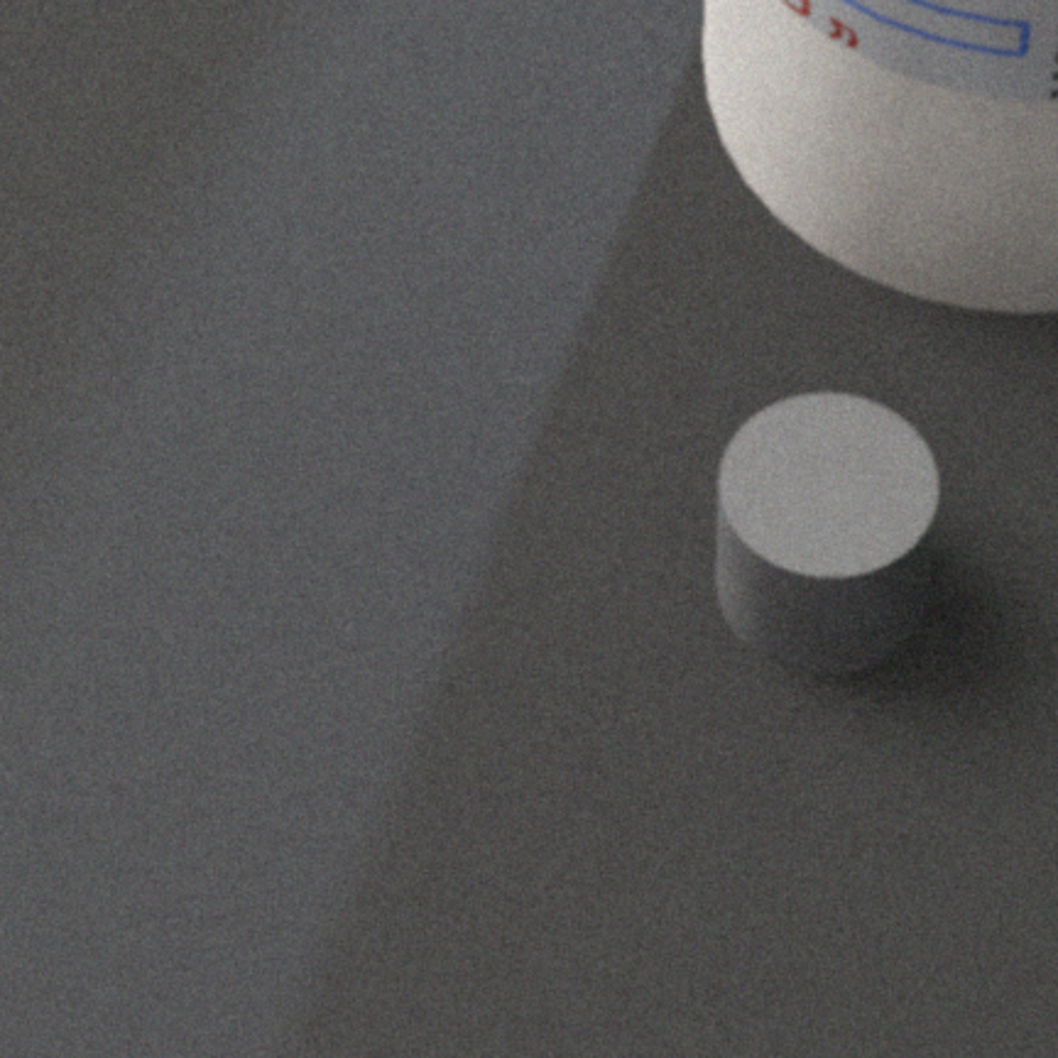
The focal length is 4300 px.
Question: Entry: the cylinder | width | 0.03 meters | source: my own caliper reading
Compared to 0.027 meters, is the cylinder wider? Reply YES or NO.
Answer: YES

